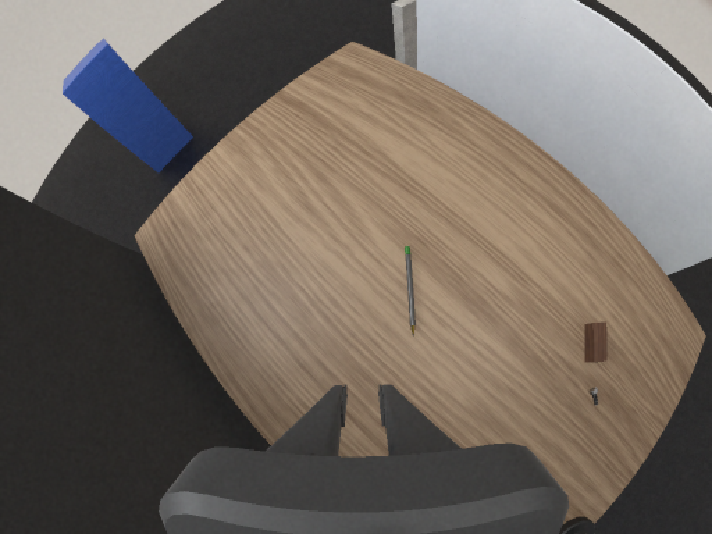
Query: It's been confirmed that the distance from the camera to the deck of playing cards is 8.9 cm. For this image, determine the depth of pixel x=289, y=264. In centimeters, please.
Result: 47.2 cm
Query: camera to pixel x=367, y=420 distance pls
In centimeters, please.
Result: 39.3 cm
